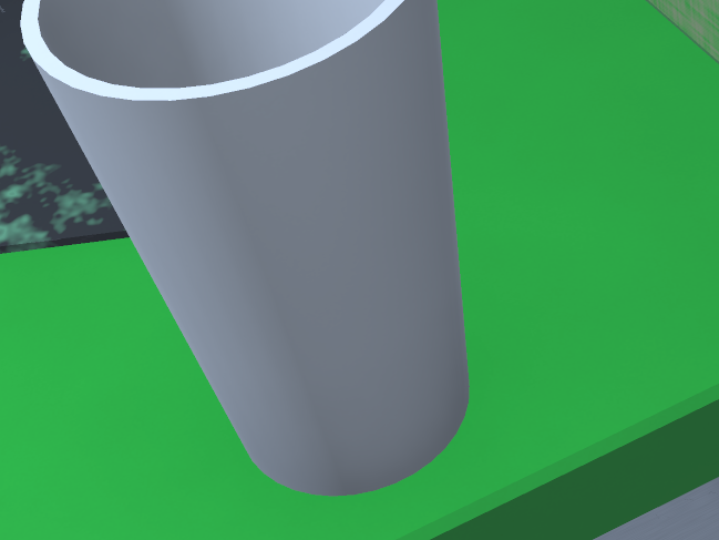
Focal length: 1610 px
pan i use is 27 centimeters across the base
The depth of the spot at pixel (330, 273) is 28 centimeters.
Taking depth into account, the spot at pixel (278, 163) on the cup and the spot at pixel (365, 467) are 8 centimeters apart.
